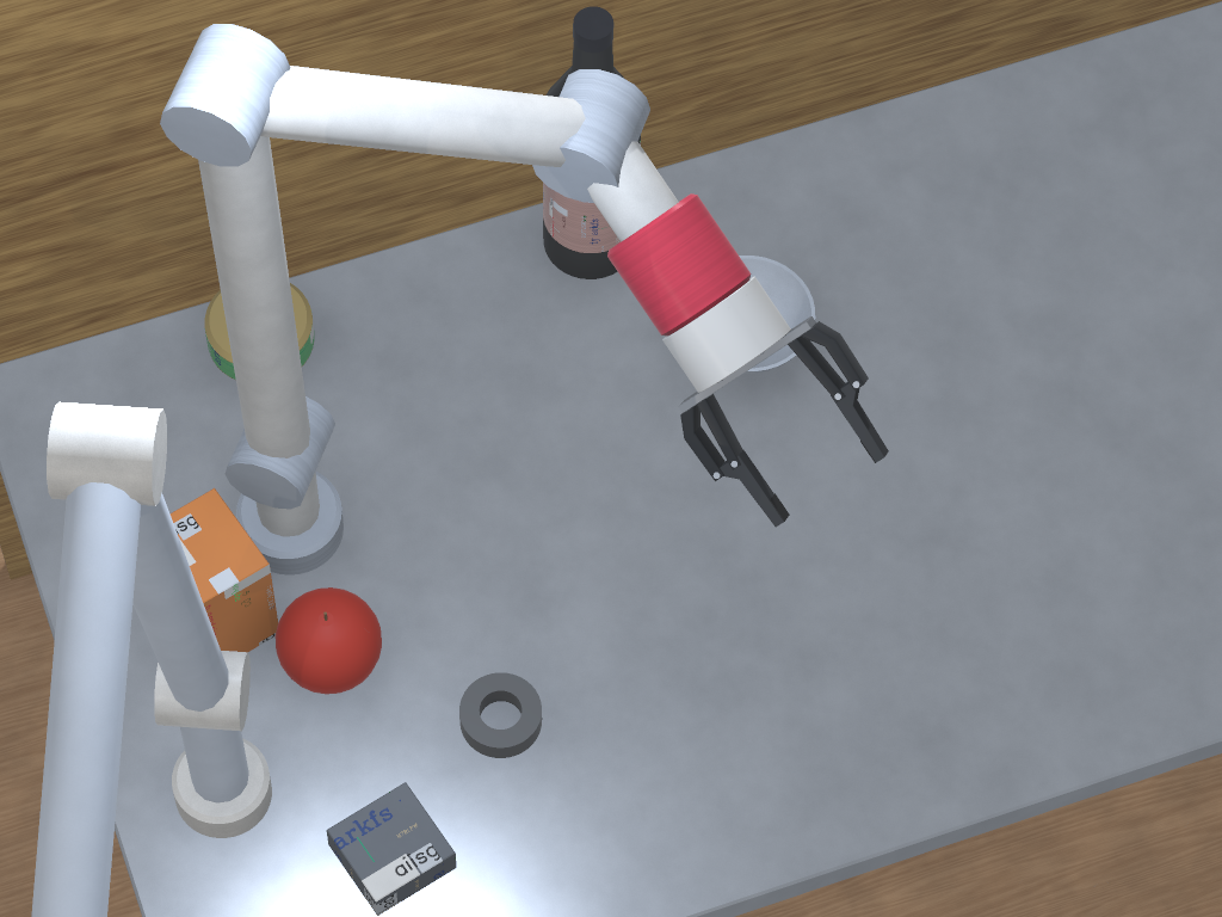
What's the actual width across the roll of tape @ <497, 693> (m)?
0.06
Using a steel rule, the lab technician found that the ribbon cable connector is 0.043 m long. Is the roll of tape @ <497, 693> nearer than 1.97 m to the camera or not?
no
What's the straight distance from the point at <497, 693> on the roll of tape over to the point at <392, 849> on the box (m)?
0.15
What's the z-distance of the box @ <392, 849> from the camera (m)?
2.69
